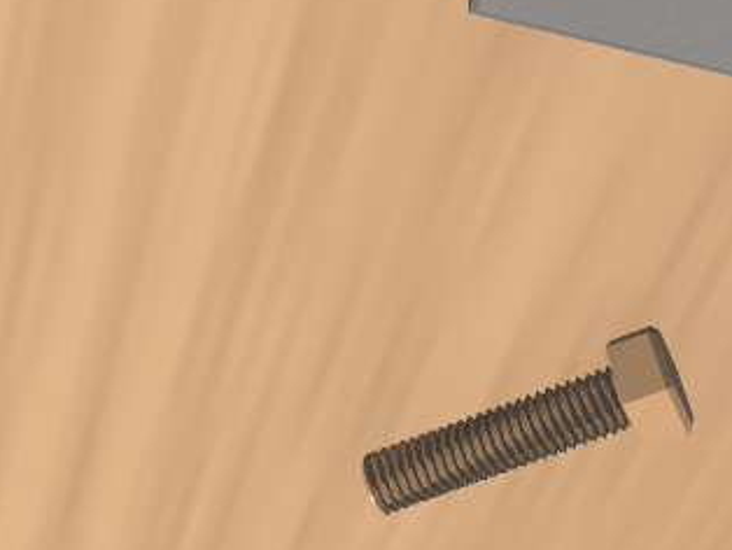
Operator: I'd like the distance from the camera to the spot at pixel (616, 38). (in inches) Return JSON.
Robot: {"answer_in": 3.5}
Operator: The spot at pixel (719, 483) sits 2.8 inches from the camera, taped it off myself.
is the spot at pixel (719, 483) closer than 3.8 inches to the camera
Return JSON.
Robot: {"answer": true}
